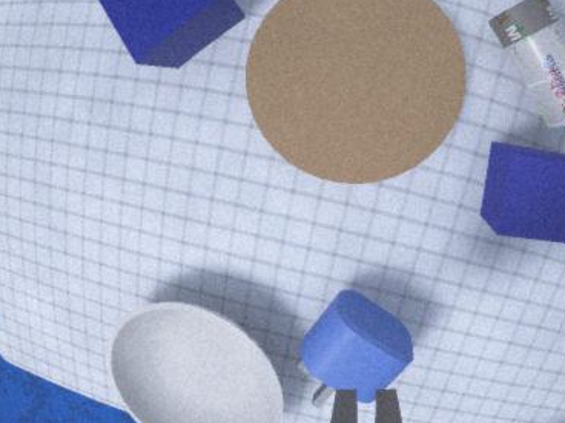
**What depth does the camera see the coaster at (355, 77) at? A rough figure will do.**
Around 0.17 metres.

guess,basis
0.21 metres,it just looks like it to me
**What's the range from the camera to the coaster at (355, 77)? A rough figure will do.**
Around 0.17 metres.

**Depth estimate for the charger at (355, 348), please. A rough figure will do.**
Around 0.17 metres.

